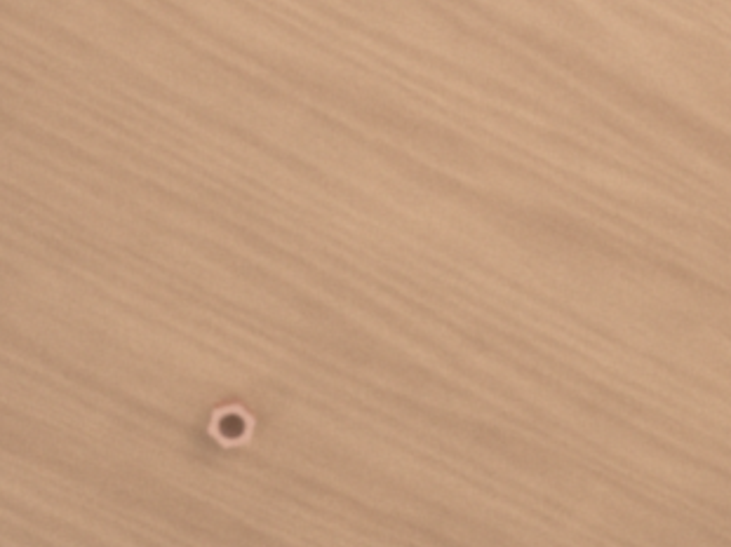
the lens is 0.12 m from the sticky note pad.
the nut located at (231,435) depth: 0.321 m
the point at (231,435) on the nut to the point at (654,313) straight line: 0.132 m
